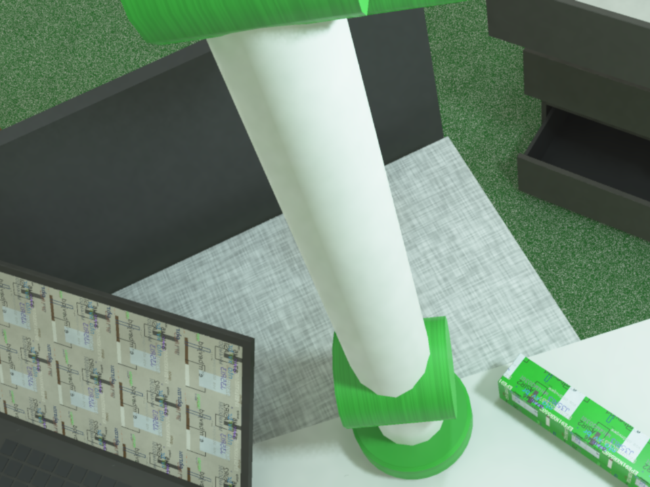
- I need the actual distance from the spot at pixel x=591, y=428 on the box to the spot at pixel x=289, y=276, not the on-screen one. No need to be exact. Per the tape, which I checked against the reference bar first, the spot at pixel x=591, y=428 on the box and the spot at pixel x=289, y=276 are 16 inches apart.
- 16 inches
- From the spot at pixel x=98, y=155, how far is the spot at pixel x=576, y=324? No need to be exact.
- 49 inches
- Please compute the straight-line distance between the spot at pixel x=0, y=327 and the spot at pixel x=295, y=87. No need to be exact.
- 26 inches
